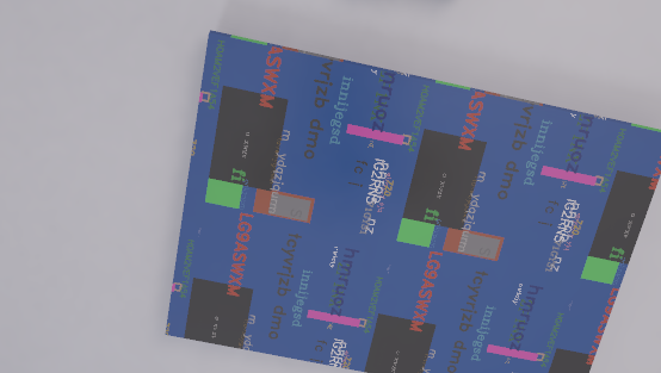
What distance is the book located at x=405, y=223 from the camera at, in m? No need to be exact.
0.2

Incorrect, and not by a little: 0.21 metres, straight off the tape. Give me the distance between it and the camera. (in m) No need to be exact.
0.21

